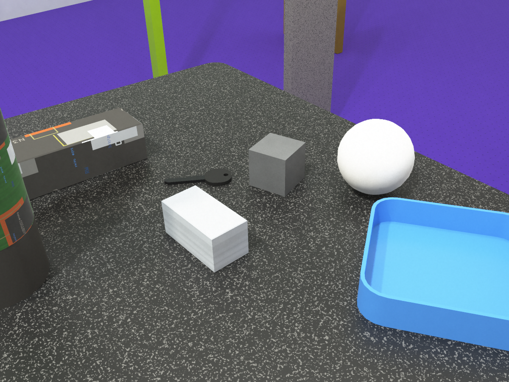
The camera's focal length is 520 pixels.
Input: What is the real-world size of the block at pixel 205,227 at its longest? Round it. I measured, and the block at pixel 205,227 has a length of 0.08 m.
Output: 0.08 m
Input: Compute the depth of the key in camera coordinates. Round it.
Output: approximately 0.53 m
